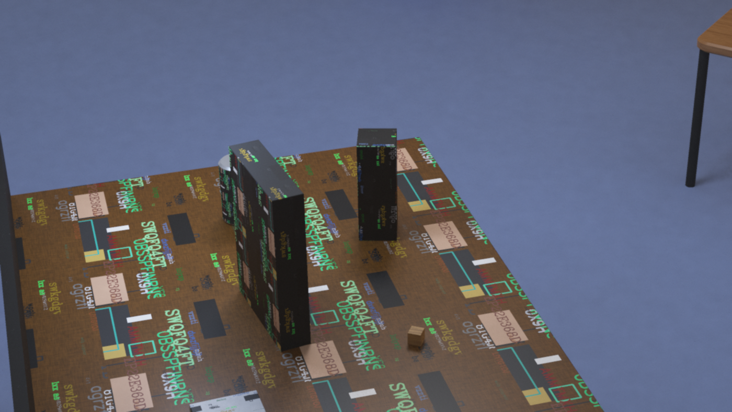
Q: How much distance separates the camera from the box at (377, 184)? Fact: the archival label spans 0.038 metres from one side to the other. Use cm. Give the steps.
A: Actual size ~ 6.9 cm
Opposite edges: (358, 185), (397, 184)
Apparent size = sqrt((397 - 358)**2 + (185 - 184)**2) = 39 px
Focal length ~ 1430 px
Depth = focal length * actual size / apparent size = 1430 * 6.9 / 39 = 253.0 cm
